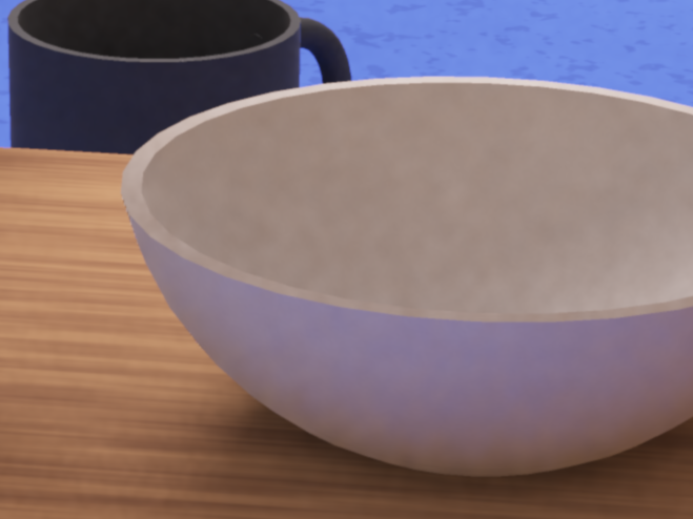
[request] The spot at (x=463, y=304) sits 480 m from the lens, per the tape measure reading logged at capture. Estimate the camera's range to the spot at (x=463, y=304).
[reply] About 485 mm, going by the photo. Is 480 m a typo?
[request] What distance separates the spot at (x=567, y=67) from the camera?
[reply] It's 1179 mm away.
